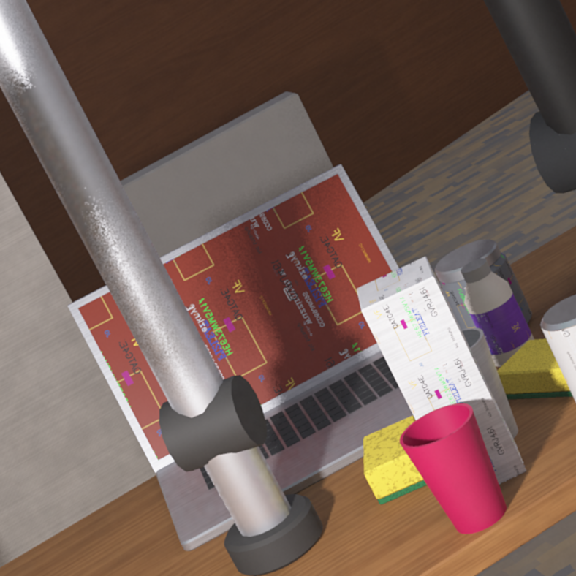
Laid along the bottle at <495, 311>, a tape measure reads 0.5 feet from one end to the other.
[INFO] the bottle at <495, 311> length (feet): 0.5
